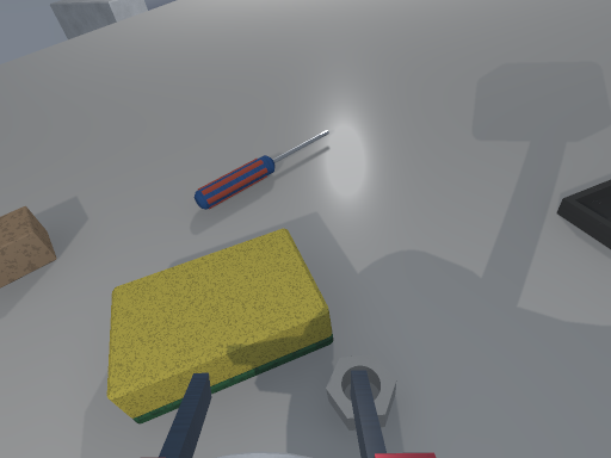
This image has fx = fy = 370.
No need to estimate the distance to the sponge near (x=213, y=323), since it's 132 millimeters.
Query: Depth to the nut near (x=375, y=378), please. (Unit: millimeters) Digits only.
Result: 127
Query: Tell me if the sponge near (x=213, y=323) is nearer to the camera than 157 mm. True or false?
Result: True
